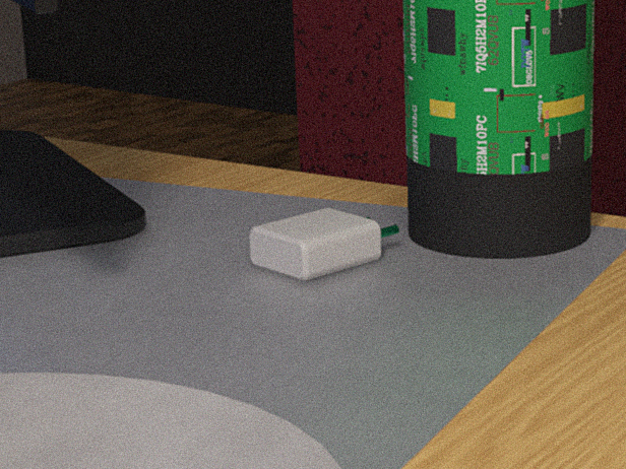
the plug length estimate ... 5.9 centimeters
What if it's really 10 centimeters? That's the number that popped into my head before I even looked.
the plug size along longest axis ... 5.9 centimeters
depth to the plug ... 77.2 centimeters
